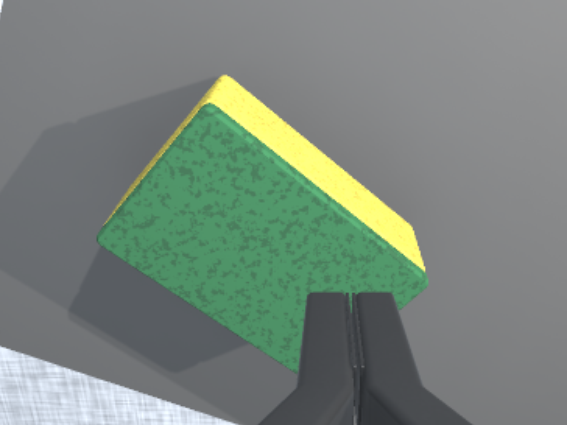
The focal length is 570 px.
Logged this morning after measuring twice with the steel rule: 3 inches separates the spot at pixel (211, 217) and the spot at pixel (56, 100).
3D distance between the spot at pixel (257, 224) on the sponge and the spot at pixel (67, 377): 6 inches
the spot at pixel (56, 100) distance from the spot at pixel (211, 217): 3 inches
